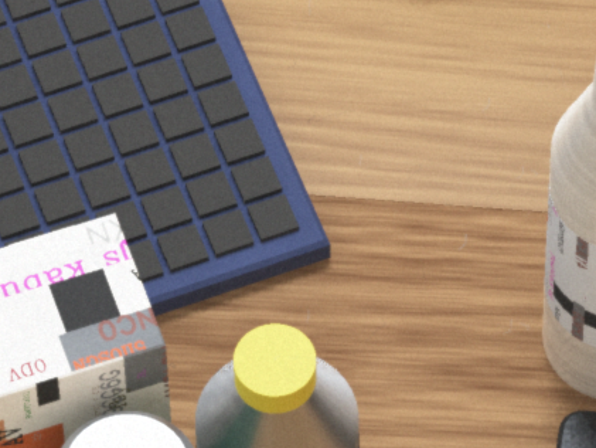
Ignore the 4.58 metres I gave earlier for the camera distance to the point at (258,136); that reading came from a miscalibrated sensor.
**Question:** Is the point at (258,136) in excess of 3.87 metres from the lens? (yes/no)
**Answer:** No

